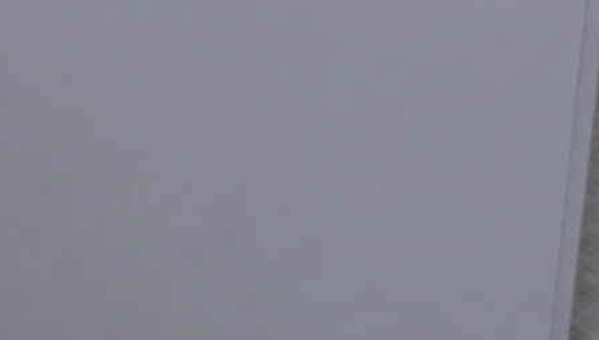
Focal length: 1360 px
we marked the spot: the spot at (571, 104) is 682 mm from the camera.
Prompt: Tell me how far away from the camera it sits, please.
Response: 682 mm.

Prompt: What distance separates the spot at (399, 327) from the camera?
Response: Around 768 mm.

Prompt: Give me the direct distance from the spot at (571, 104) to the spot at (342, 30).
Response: Around 120 mm.

